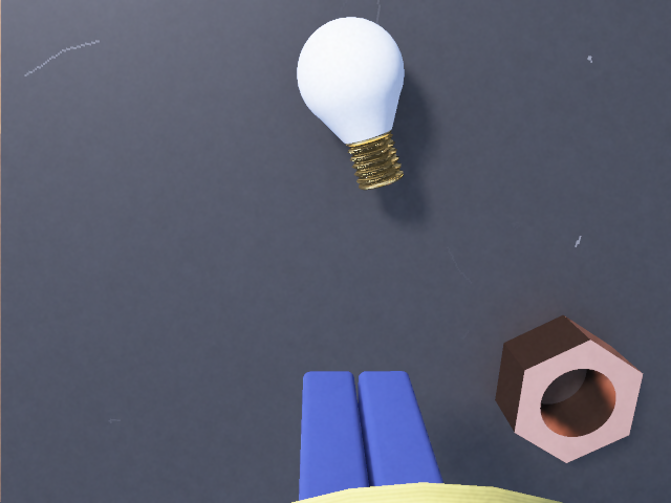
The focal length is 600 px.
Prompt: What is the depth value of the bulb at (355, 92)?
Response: Roughly 15.2 cm.

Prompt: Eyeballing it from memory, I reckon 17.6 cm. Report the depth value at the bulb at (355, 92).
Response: It's about 15.2 cm away.

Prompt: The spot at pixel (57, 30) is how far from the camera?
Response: Roughly 17 cm.

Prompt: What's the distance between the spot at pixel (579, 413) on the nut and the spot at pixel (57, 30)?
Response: About 20.4 cm.

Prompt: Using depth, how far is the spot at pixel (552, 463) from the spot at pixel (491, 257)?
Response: Roughly 8.6 cm in a straight line.

